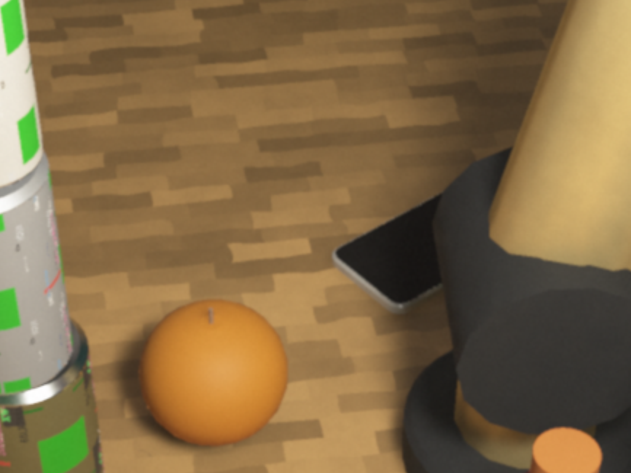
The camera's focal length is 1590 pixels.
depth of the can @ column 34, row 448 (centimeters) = 80.9
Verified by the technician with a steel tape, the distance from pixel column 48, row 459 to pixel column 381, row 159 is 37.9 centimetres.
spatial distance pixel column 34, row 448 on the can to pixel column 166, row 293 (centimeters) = 21.2
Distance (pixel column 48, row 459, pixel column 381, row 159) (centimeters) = 37.9
